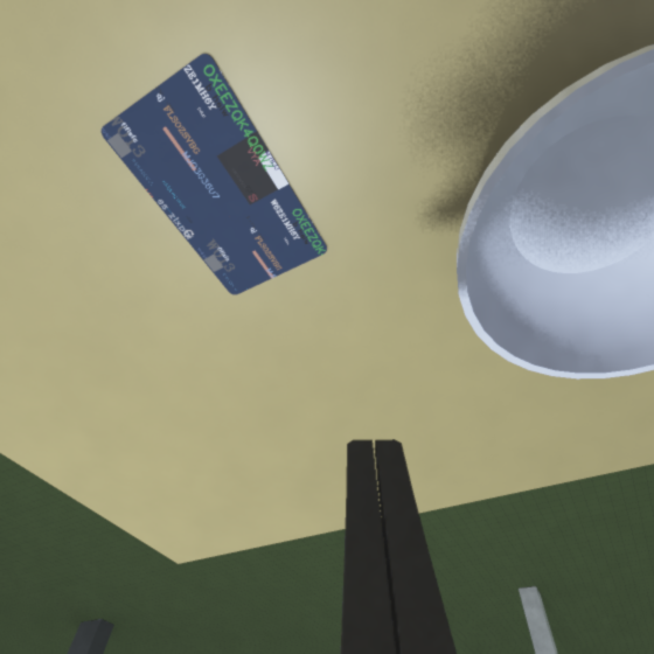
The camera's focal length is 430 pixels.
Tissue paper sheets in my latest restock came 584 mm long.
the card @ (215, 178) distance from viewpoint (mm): 172
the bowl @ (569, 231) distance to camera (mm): 174
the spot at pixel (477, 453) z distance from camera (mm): 275
